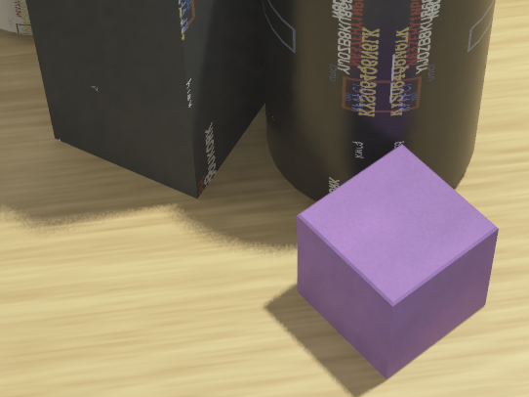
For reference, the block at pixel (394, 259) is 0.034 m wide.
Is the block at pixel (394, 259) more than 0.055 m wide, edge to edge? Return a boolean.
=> false
